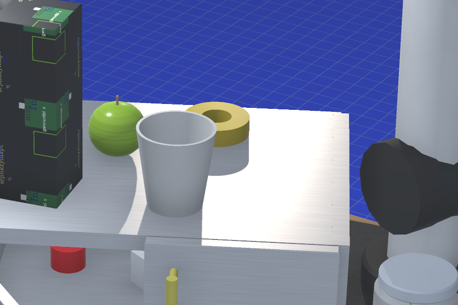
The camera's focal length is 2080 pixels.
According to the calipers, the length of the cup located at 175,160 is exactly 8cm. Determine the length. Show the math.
Physical size ≈ 8.0 cm (your figure)
Answer: 8.0 cm
